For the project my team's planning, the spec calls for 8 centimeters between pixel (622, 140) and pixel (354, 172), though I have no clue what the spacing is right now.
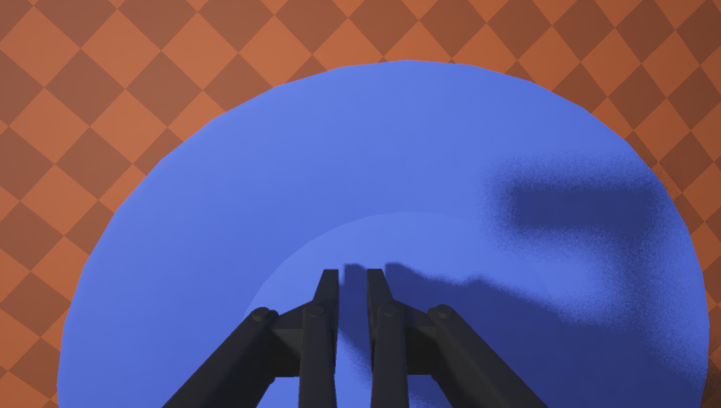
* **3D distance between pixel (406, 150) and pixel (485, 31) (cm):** 6
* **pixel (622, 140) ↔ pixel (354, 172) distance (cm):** 10
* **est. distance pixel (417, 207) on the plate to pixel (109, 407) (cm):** 14
